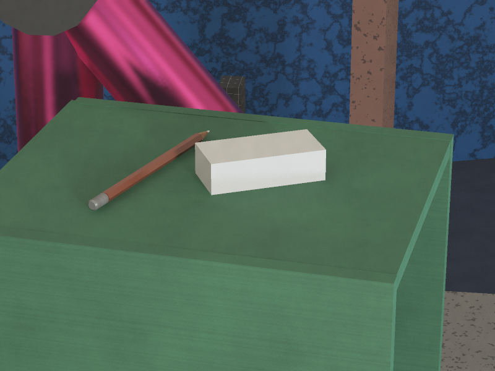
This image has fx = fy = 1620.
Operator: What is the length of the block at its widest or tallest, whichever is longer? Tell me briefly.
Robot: Maybe 8.6 centimeters.
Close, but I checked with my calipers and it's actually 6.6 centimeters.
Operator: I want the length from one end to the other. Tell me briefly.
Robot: The stated value is 6.6 centimeters.
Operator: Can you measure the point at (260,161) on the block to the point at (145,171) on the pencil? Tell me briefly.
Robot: I get 6 centimeters.
